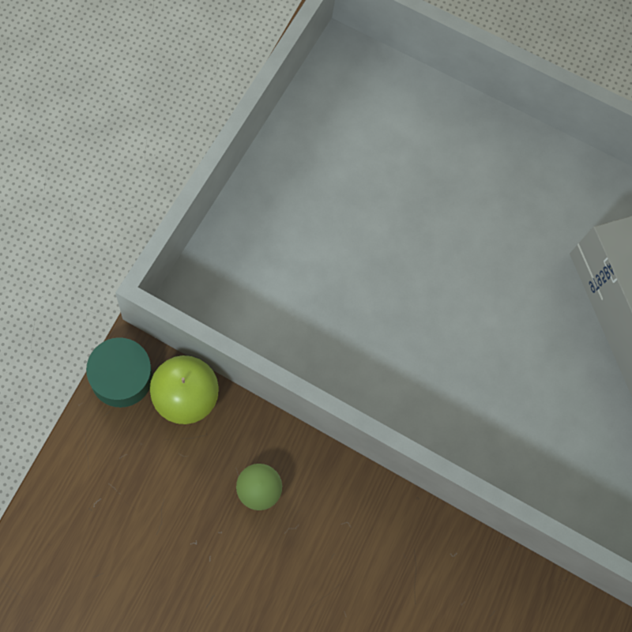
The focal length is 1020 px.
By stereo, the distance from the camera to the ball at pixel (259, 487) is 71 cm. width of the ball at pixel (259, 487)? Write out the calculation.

Depth = 71.0 cm (as stated)
Edge pixels: (236, 487), (281, 487)
Size in pixels = 281 − 236 = 45 px
Physical size = depth × size in pixels / focal length = 71.0 × 45 / 1020 = 3.1 cm
